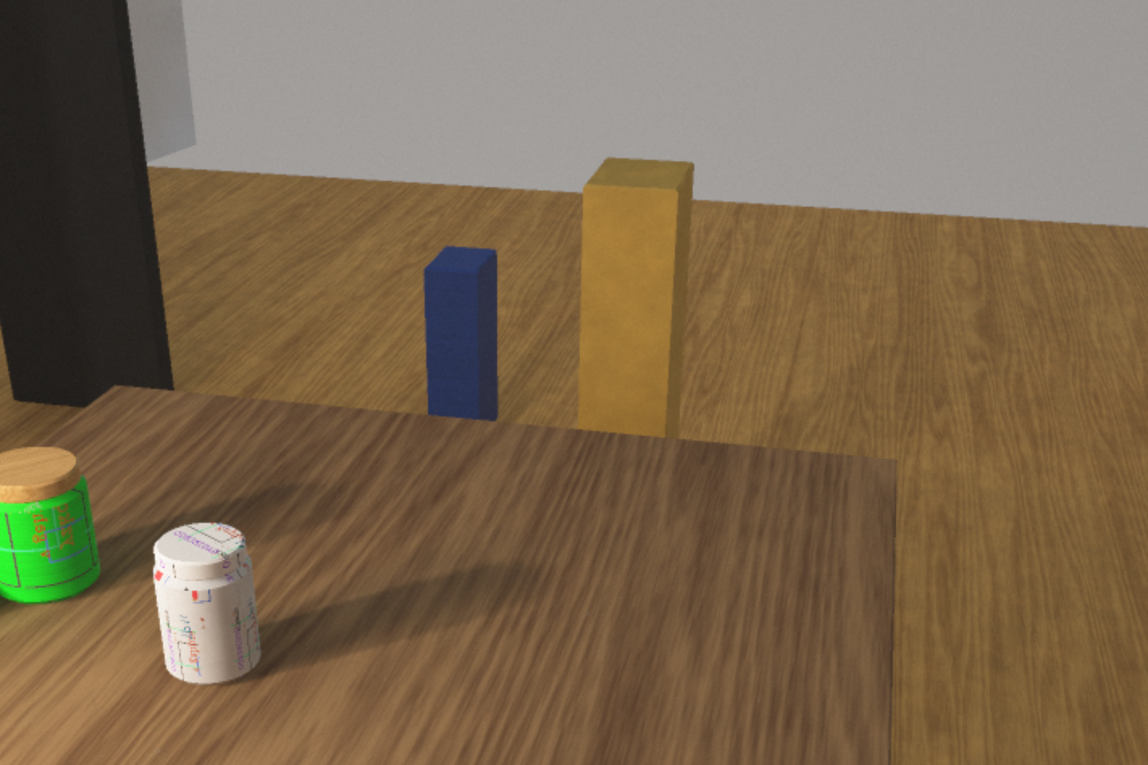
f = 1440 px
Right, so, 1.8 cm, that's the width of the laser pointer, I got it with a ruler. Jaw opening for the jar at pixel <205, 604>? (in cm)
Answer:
I'd estimate 6.6cm.
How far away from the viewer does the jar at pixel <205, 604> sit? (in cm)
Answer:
100.2cm from the camera.
